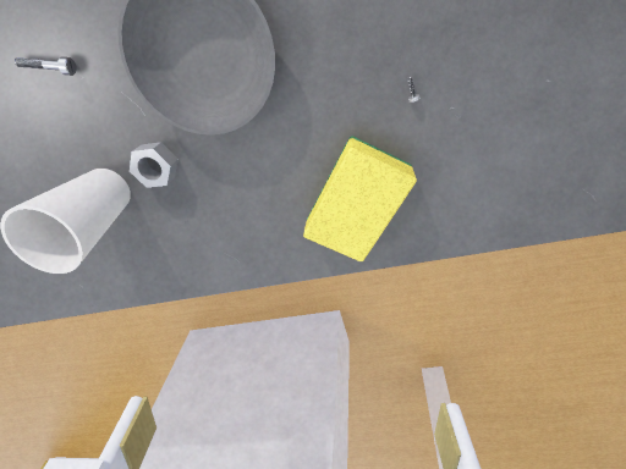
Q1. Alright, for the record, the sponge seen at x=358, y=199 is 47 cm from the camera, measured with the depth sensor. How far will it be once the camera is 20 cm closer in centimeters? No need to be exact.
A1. That would be 27 cm.

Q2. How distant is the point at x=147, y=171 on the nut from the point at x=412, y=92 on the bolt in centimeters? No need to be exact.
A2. I get 35 cm.

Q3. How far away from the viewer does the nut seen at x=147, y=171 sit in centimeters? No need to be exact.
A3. It's 52 cm away.

